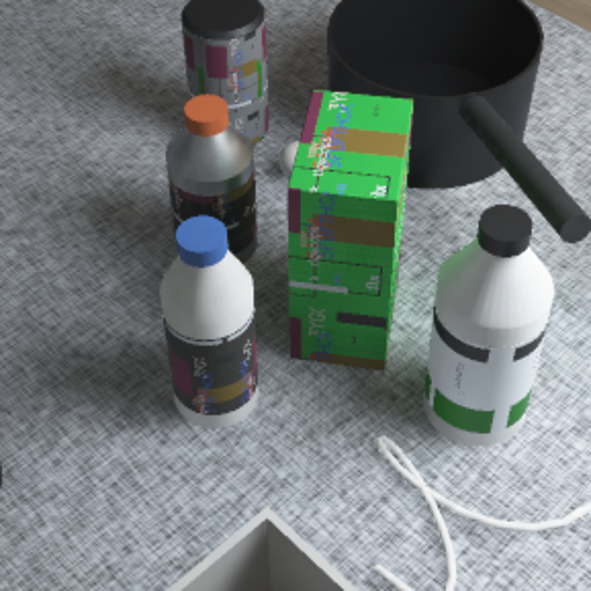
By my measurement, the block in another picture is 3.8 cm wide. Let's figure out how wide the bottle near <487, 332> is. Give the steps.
Distance from the camera ≈ 68.6 cm
Opposite edges: (434, 317), (545, 333)
Size in the image = √((545 − 434)² + (333 − 317)²) = 112 px
Focal length ≈ 1150 px
True size = distance from the camera × size in the image / focal length = 68.6 × 112 / 1150 = 6.7 cm
